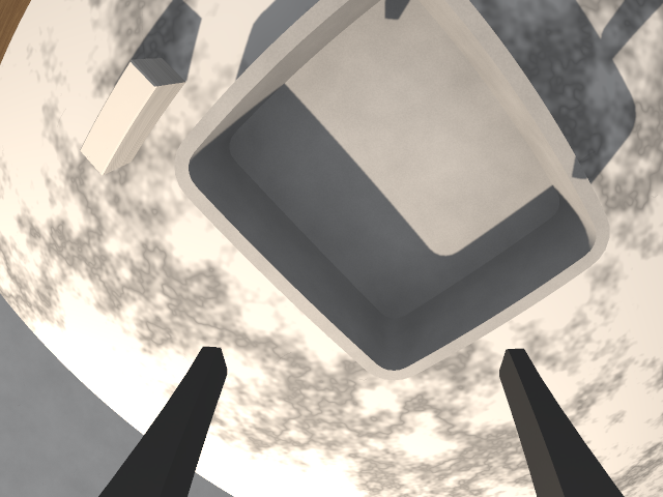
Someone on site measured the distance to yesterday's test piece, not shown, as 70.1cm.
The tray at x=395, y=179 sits 19cm from the camera.
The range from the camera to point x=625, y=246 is 18.5cm.
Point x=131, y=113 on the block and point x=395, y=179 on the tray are 13.8cm apart.
